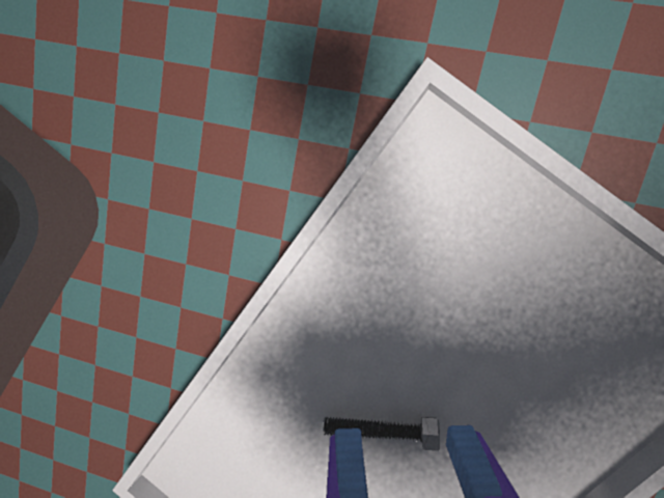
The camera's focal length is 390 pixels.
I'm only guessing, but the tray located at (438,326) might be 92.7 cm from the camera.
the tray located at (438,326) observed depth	12.6 cm
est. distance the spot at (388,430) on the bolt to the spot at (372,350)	2.6 cm
